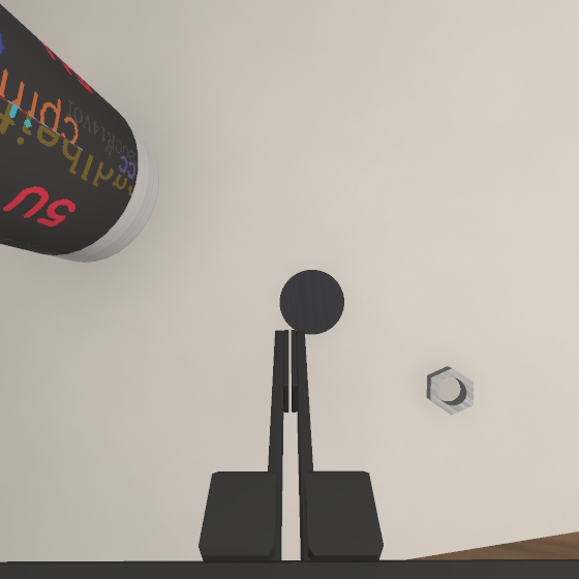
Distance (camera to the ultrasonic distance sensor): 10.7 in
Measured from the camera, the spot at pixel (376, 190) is 5.1 in away.
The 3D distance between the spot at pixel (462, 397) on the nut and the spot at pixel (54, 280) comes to 6.8 in.
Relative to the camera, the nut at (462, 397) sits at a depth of 4.4 in.
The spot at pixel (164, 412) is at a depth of 5.3 in.
